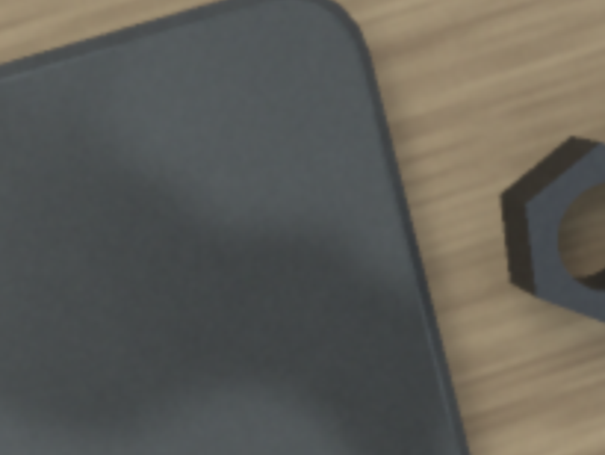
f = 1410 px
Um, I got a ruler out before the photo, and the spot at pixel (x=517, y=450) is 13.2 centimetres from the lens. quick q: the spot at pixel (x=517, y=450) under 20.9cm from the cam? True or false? True.
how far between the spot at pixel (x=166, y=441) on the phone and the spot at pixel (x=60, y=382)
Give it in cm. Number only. 1.1
